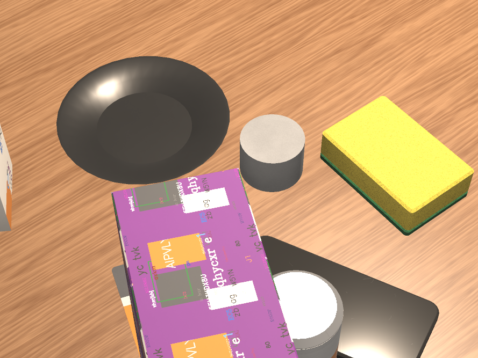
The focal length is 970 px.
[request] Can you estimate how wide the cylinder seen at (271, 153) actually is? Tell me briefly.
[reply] Roughly 50 mm.
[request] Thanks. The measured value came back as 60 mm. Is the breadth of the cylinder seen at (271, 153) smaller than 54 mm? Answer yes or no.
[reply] No.
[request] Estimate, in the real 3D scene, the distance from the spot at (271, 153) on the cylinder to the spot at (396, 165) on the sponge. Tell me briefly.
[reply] It comes to 116 mm.
